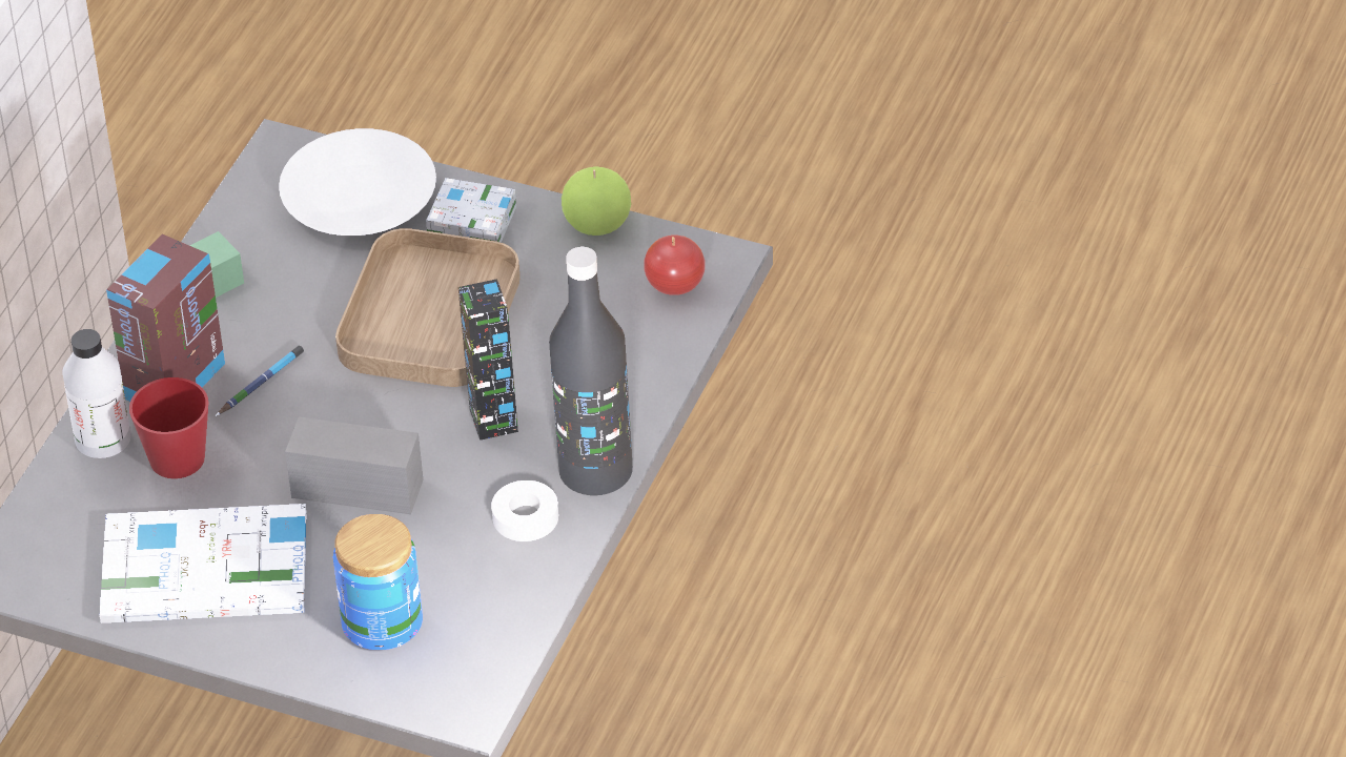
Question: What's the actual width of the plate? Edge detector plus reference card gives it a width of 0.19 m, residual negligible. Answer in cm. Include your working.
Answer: Real span = 19.0 cm (your figure)
Answer: 19.0 cm
